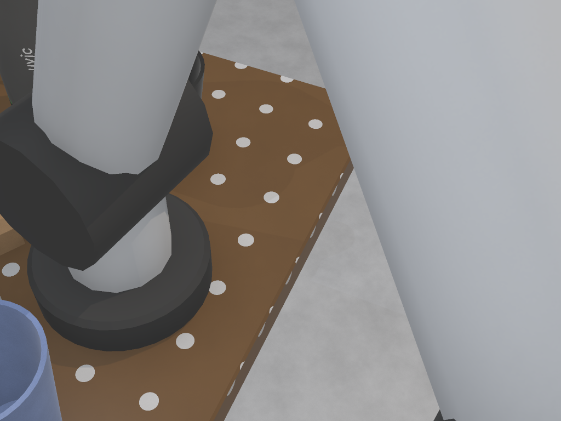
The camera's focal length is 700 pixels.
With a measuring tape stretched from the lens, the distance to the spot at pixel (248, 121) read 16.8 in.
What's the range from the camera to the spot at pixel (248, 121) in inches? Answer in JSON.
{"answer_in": 16.8}

